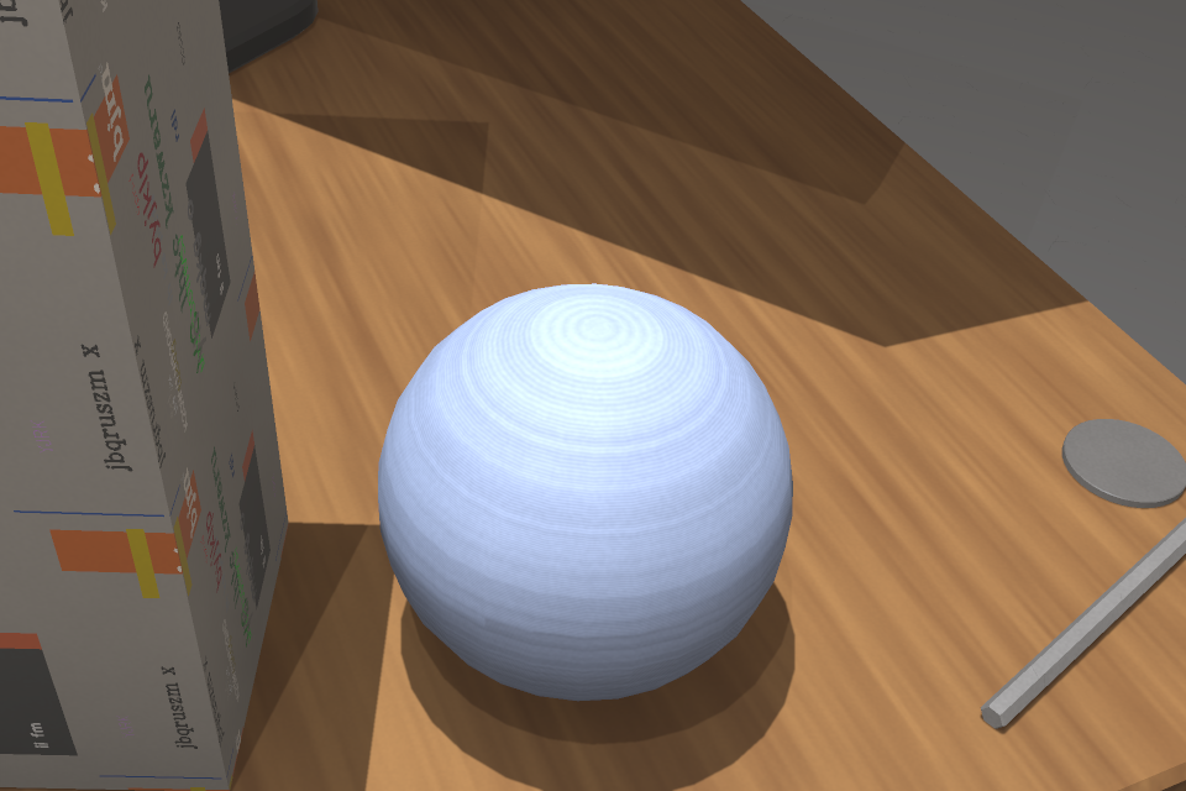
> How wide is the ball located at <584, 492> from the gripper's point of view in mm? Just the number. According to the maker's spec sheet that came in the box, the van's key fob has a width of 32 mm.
63
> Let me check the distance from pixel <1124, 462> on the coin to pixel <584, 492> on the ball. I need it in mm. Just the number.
145
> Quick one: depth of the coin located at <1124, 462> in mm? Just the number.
276
